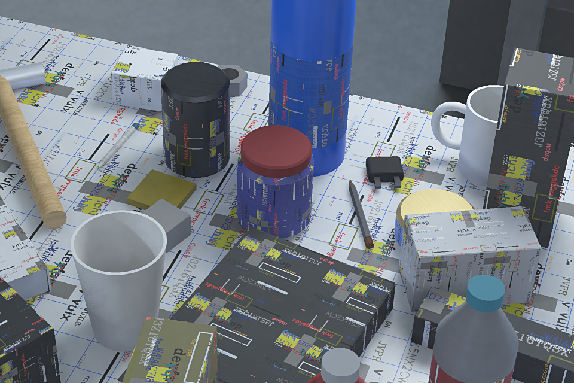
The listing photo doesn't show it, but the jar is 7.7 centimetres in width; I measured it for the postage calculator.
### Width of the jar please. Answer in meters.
0.077m

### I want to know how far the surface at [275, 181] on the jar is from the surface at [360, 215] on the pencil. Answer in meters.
0.124m

